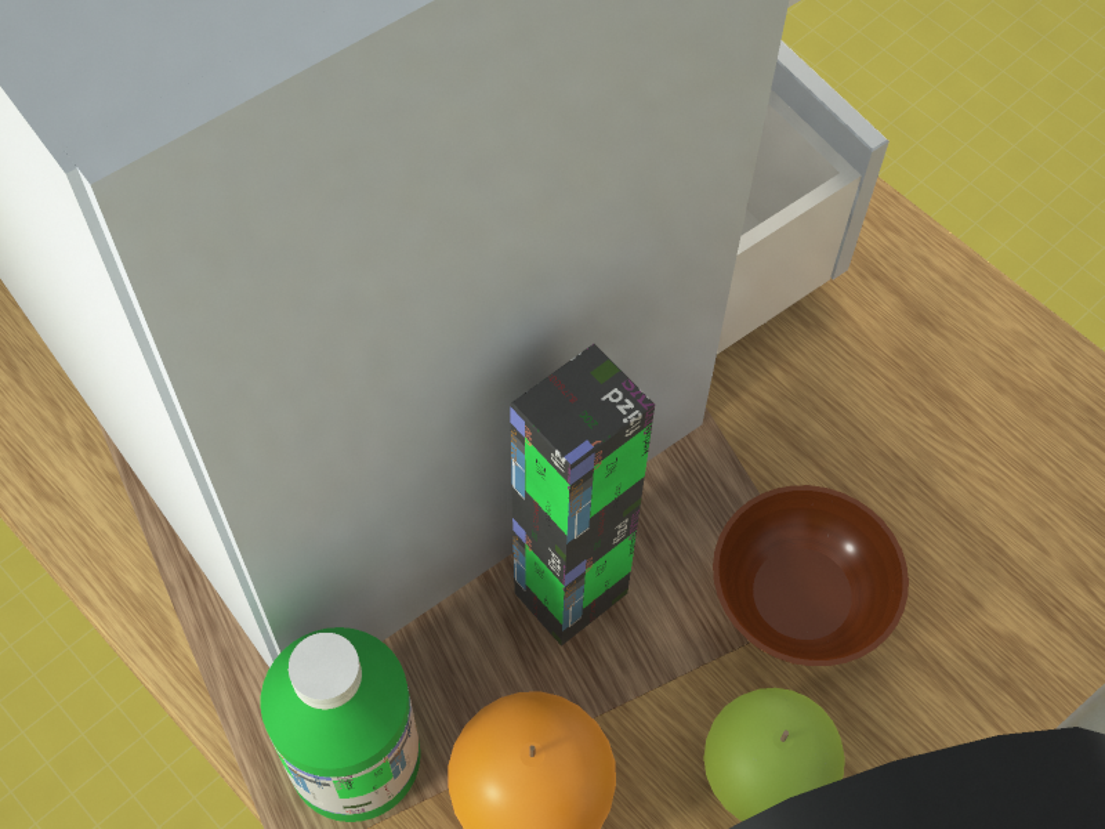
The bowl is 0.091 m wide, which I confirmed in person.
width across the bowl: 0.091 m
